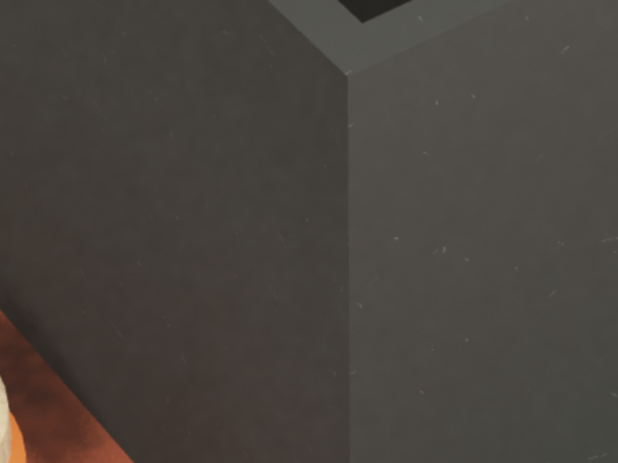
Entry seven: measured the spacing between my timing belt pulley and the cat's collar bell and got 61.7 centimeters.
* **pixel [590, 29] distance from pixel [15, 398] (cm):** 26
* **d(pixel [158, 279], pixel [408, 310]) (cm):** 10.1
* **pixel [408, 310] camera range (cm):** 83.1
